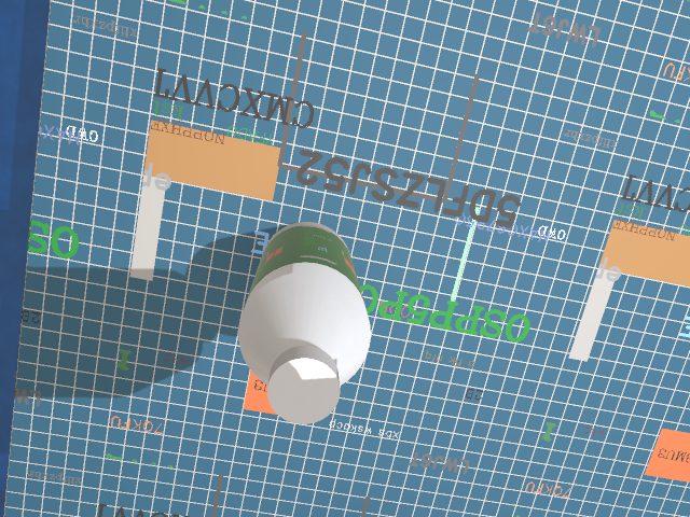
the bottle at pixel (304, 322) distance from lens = 26 centimeters
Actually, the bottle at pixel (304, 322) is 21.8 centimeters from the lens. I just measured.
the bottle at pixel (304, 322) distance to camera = 21.8 centimeters
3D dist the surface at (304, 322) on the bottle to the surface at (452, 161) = 17.7 centimeters
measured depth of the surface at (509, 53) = 33.6 centimeters
